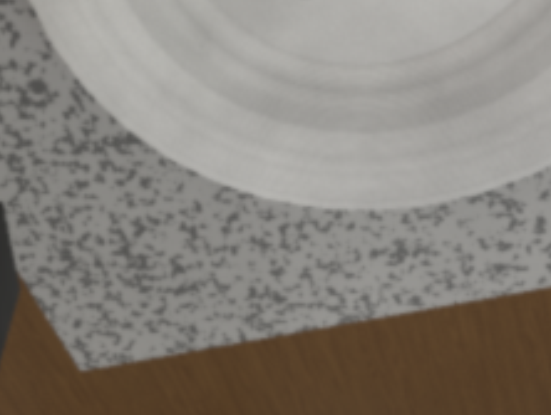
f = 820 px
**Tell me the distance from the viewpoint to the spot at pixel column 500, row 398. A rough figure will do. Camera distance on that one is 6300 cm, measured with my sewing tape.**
About 169 cm, going by the photo. Is 6300 cm a typo?

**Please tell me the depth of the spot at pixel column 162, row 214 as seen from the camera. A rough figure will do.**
About 28 cm

